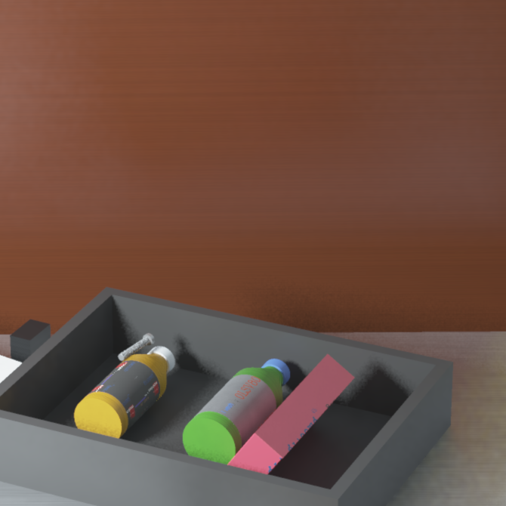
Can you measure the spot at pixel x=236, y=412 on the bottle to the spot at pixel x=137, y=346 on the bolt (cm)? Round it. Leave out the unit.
18
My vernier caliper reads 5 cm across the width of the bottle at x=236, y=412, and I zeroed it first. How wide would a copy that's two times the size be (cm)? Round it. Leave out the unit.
10
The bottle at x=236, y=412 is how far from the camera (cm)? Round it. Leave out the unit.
264
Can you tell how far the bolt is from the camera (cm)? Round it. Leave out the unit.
276
